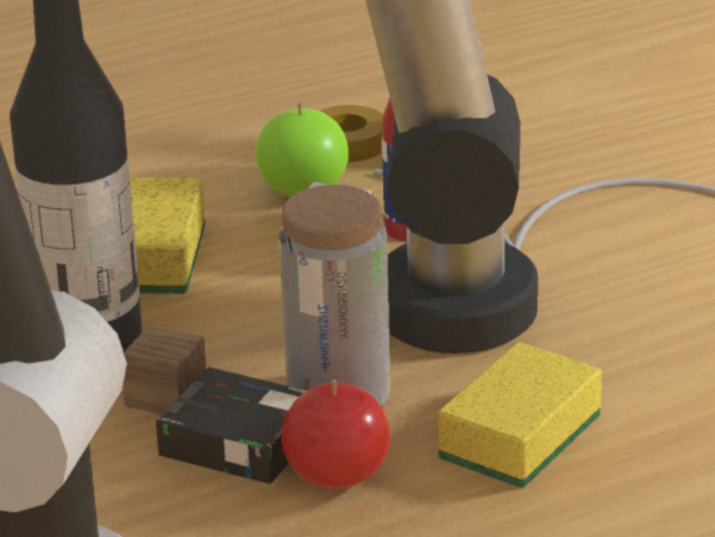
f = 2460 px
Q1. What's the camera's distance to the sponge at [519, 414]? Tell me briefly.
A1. Approximately 1.61 meters.

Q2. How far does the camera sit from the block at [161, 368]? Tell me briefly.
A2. Approximately 1.65 meters.

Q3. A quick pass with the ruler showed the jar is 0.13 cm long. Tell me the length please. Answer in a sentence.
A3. About 0.13 meters, going by the photo. Is 0.13 cm a typo?

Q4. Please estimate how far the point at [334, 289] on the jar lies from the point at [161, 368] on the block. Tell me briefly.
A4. Just about 0.14 meters.

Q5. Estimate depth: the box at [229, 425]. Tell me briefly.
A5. Depth: 1.61 meters.

